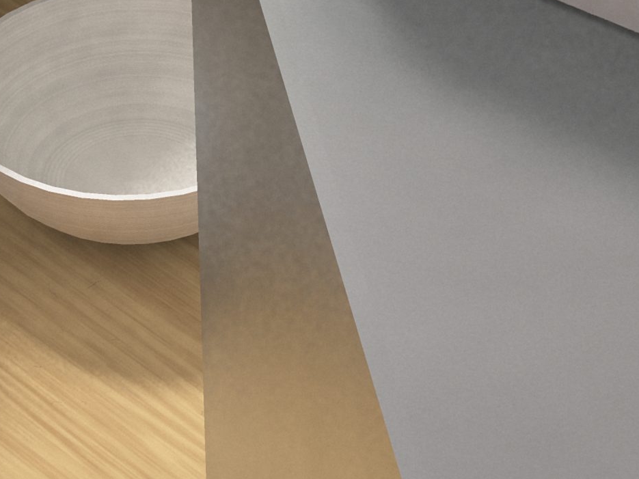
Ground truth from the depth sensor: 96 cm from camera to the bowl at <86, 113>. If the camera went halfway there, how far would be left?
48 cm

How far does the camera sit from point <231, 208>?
~56.4 cm

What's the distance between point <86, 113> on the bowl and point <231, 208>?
~40.6 cm

